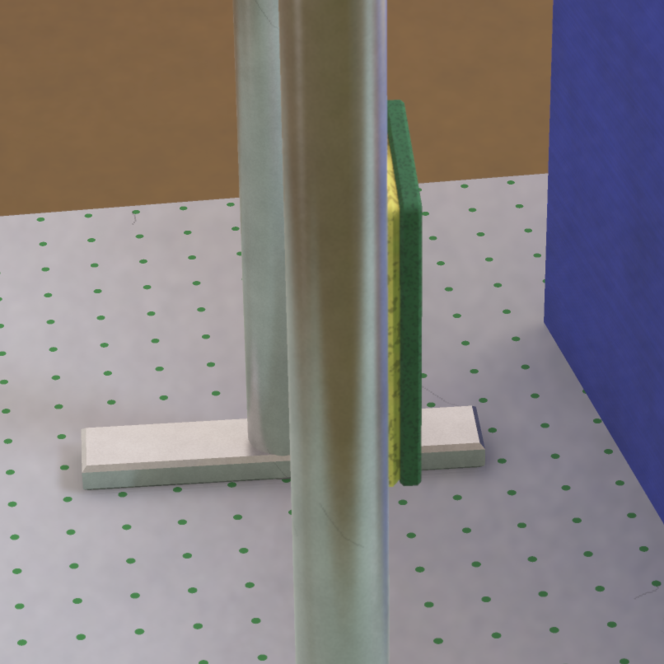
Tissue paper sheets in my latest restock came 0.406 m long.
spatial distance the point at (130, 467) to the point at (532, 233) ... 0.257 m
